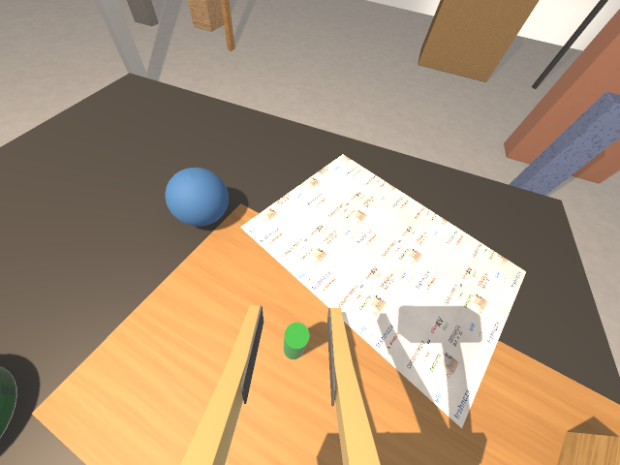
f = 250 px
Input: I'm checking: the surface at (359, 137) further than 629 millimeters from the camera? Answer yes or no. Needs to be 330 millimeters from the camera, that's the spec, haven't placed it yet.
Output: yes
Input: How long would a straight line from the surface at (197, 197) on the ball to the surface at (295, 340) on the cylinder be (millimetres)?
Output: 173 millimeters
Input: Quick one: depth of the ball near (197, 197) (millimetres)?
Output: 261 millimeters
